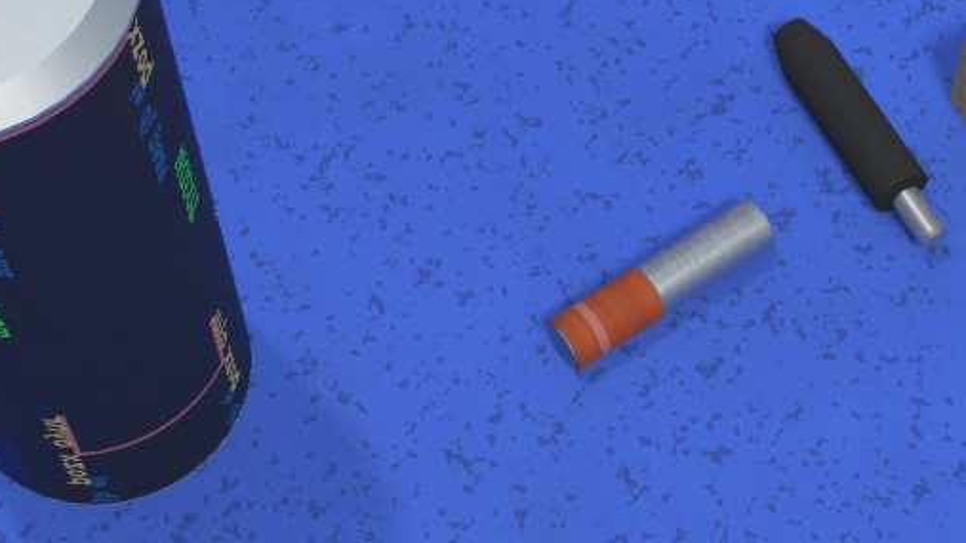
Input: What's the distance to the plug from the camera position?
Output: 16.9 inches
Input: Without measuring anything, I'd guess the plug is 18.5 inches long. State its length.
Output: 2 inches
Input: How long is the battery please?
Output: 1.8 inches
